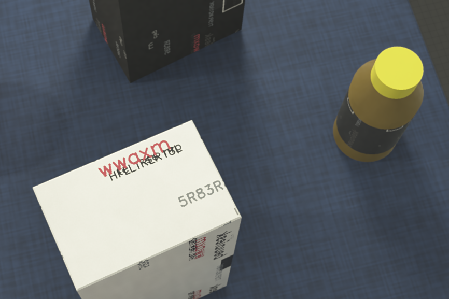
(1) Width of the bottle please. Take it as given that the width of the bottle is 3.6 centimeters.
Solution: 3.6 centimeters
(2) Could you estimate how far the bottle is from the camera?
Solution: 40 centimeters
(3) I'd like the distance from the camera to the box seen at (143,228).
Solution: 31.3 centimeters
